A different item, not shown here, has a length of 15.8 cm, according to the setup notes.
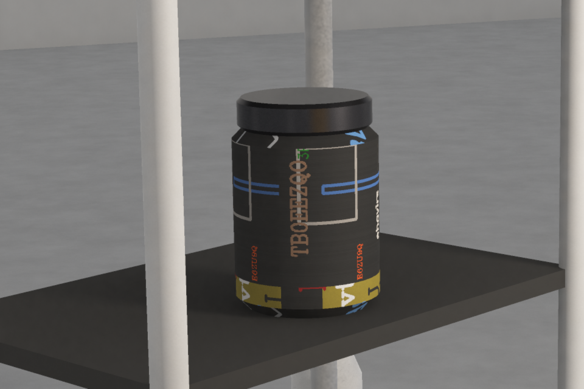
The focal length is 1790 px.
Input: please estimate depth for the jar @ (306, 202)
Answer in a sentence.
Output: Along the camera's viewing axis, the jar @ (306, 202) is 82.9 cm out.
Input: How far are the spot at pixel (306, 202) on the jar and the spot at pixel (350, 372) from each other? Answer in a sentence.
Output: The direct distance between the spot at pixel (306, 202) on the jar and the spot at pixel (350, 372) works out to 29.8 cm.
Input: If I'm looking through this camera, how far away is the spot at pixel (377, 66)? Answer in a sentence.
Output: The camera is separated from the spot at pixel (377, 66) by 333.2 cm.
